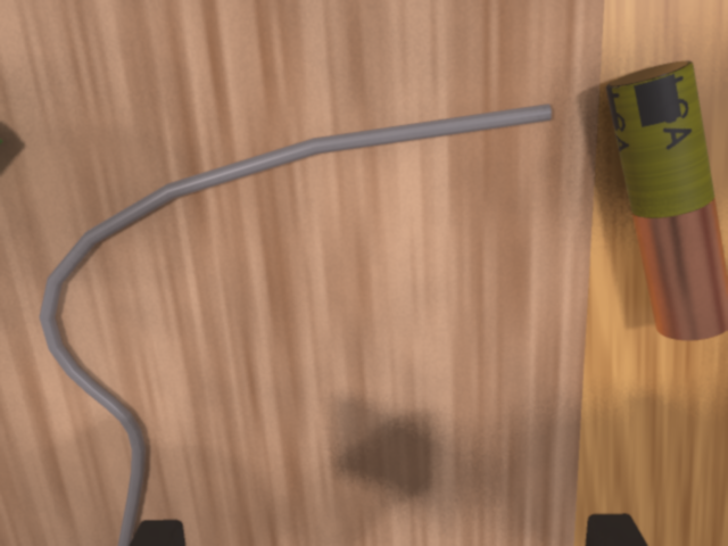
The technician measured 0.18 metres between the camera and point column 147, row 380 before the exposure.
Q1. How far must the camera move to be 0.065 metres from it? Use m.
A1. 0.115

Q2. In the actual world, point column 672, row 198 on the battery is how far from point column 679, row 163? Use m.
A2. 0.008

